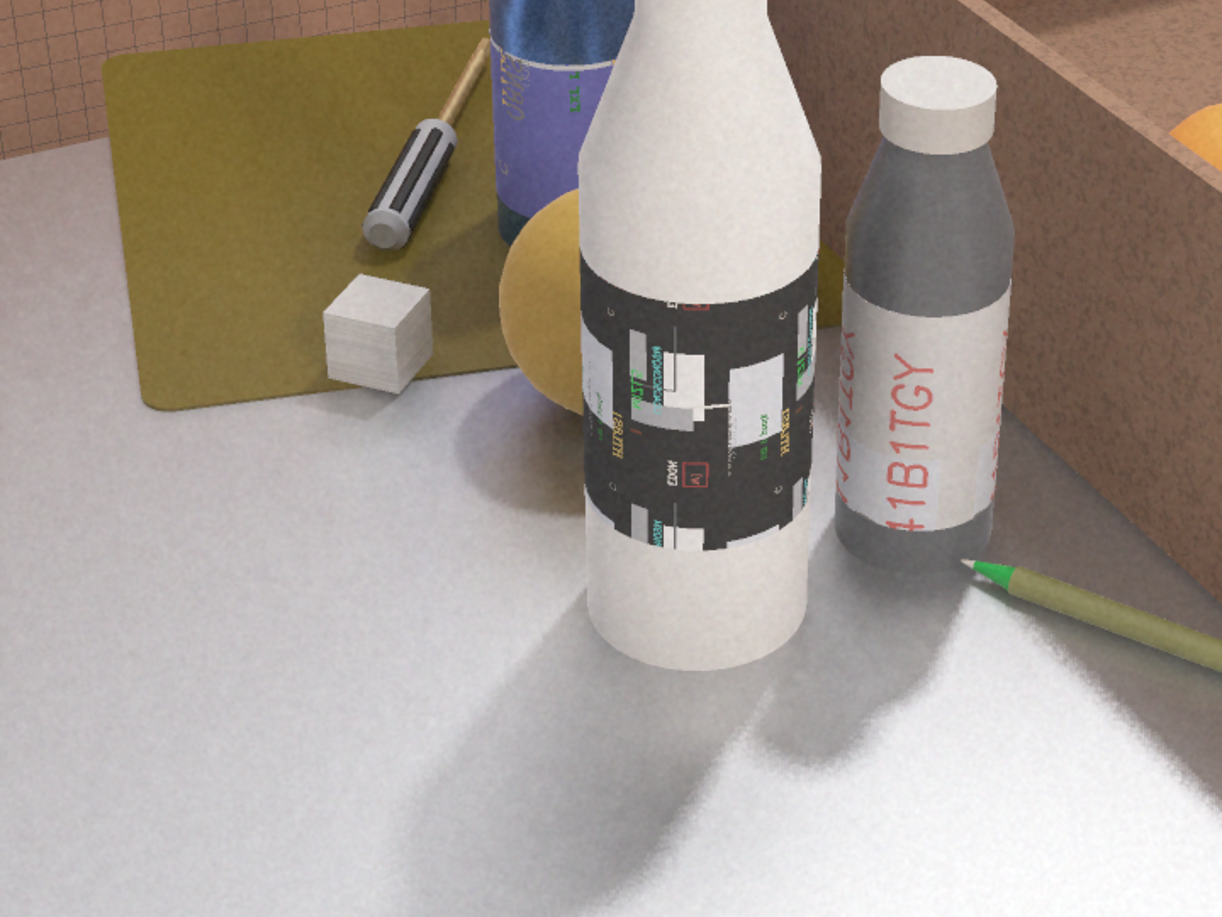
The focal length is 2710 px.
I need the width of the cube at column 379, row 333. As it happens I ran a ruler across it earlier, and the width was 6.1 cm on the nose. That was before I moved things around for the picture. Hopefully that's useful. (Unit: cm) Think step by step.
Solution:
Real size ~ 6.1 cm (your figure)
Answer: 6.1 cm
